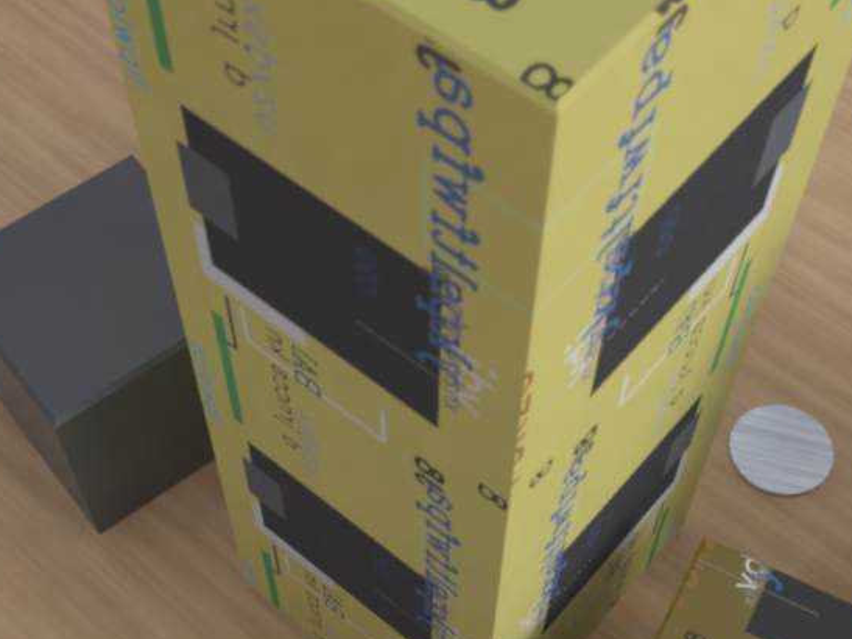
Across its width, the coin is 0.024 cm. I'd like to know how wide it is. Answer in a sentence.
0.024 cm can't be right. It looks like about 0.024 meters.
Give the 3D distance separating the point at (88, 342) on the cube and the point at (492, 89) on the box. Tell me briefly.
Around 0.181 meters, point to point.
